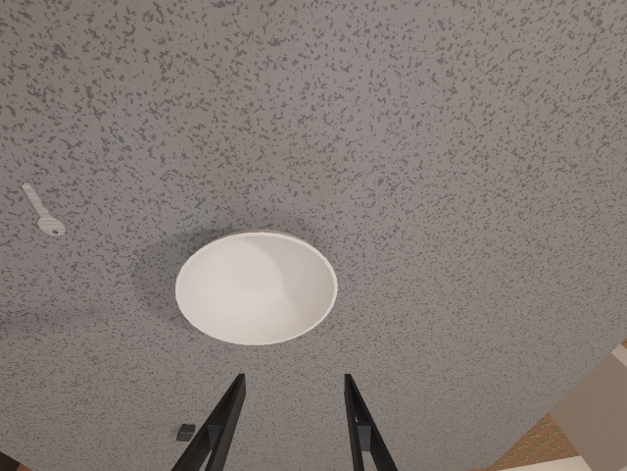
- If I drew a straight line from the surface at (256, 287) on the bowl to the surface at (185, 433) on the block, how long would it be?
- 32.6 cm
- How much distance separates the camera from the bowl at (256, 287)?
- 29.2 cm
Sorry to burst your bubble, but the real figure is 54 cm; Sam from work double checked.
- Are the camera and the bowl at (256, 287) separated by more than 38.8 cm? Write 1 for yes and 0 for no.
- 1
